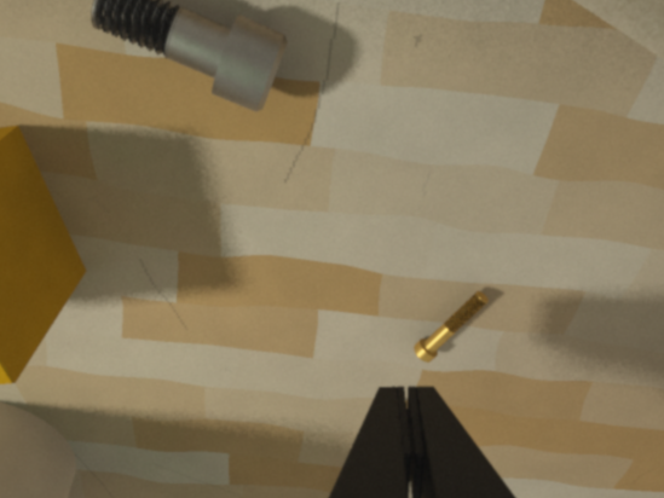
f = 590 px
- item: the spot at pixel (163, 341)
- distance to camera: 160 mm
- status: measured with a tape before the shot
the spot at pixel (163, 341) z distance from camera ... 160 mm
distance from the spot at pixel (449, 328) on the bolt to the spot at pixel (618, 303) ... 44 mm
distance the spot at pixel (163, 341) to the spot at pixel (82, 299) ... 23 mm
